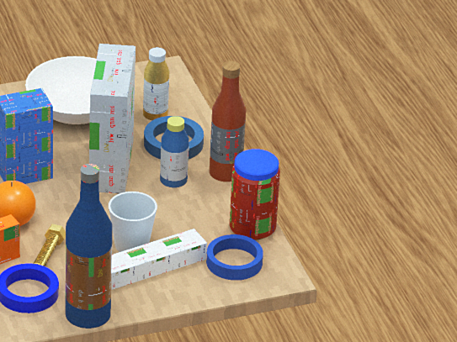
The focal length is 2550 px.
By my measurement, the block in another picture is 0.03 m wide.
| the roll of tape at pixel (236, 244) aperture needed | 0.09 m. |
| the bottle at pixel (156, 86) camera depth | 4.66 m. |
